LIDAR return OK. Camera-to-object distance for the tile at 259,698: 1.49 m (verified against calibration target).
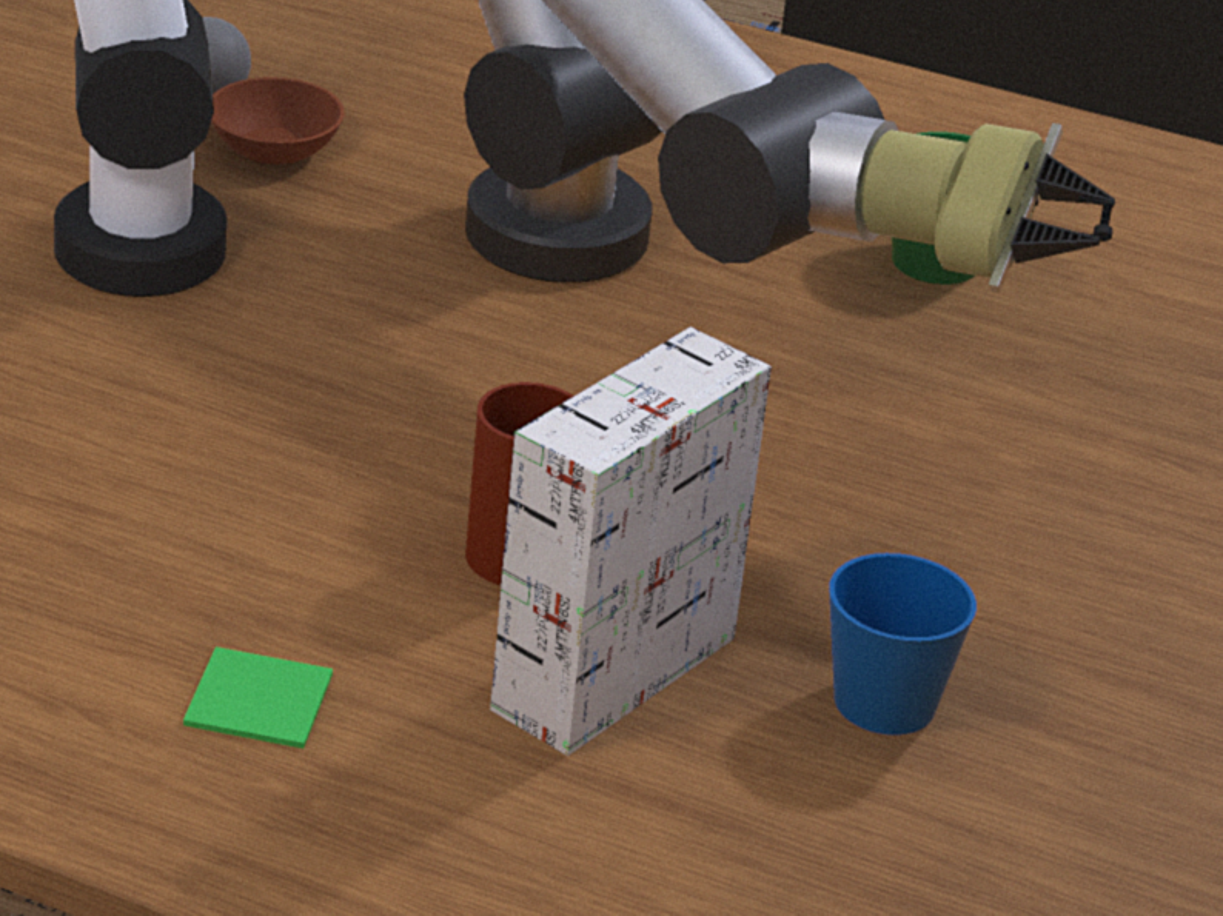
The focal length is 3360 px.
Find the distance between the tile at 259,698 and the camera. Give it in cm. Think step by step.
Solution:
Depth = 149.0 cm (given)
There's nothing to calculate: the depth is 149.0 cm.
